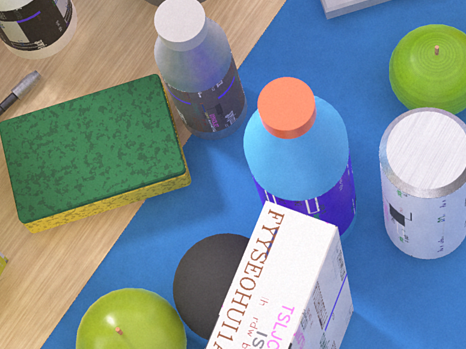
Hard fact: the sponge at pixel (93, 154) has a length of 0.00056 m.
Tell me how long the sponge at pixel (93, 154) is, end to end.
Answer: 0.00056 m can't be right. It looks like about 0.113 m.
